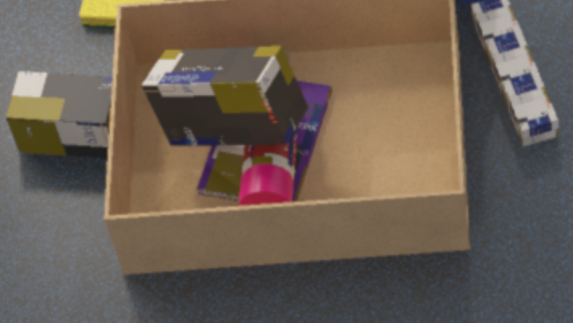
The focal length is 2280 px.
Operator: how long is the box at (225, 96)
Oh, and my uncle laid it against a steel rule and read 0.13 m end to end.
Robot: 0.13 m
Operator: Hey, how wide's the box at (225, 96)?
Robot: 0.08 m
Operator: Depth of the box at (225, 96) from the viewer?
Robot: 1.88 m
